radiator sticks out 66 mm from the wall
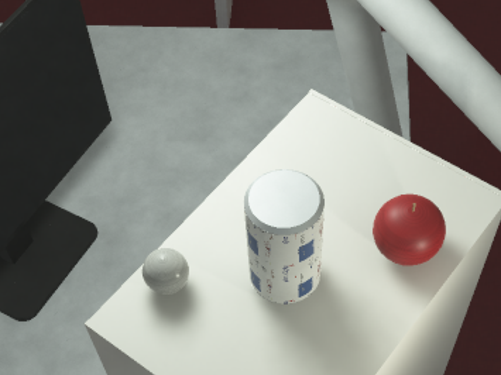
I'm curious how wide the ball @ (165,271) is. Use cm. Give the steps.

Depth: about 76.2 cm
Opposite edges: (143, 271), (188, 271)
Span in pixels = 188 - 143 = 45 px
Focal length: about 850 px
Physical span = depth * span in pixels / focal length = 76.2 * 45 / 850 = 4.0 cm
